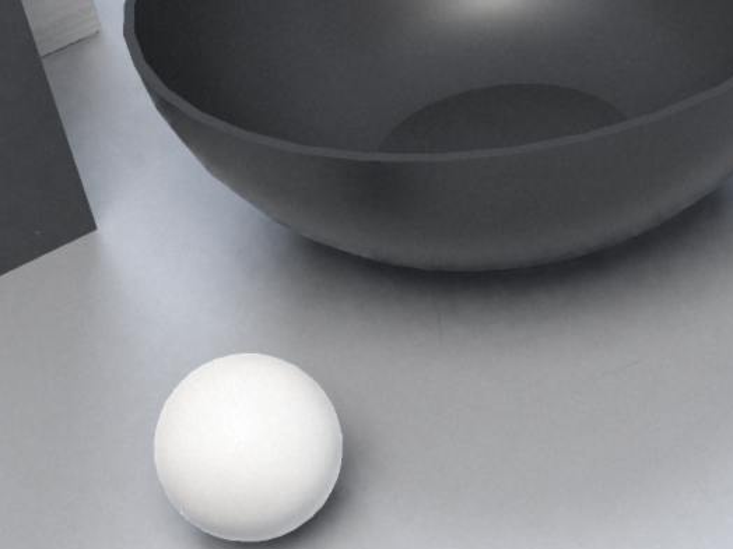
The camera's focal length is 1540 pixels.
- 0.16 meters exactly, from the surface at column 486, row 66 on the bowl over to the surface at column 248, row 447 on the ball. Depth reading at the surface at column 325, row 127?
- 0.373 meters
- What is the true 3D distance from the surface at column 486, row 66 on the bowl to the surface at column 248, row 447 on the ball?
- 0.16 meters
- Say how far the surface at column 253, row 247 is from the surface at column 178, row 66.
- 0.044 meters
